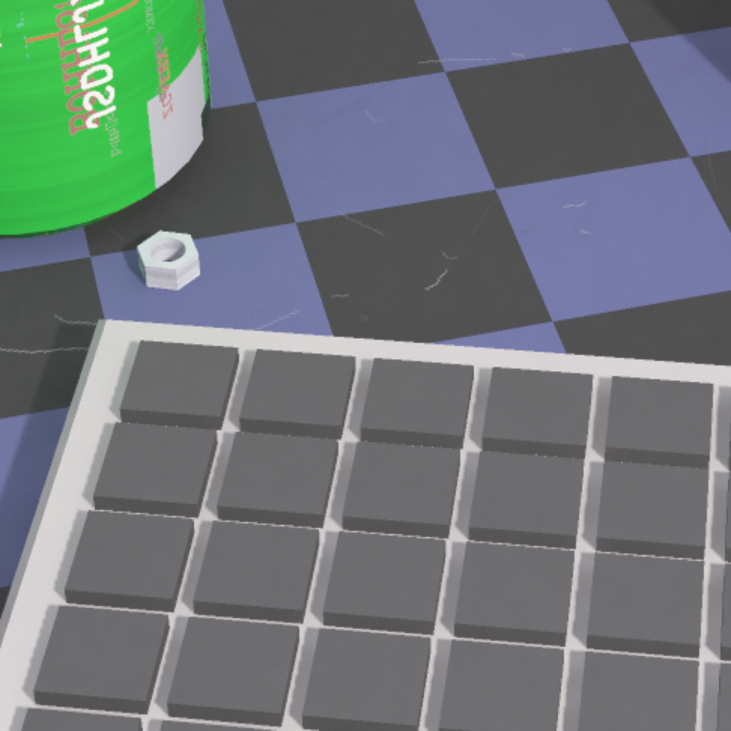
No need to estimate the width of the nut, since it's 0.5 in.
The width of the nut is 0.5 in.
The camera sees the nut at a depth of 21.9 in.
